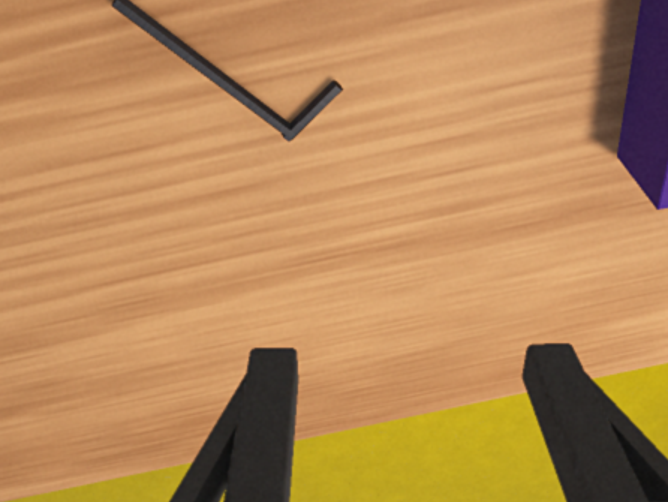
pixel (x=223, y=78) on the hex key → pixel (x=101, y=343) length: 14.8 centimeters
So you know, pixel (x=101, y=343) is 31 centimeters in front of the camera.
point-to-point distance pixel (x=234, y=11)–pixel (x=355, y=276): 12.9 centimeters
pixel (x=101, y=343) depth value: 31 centimeters
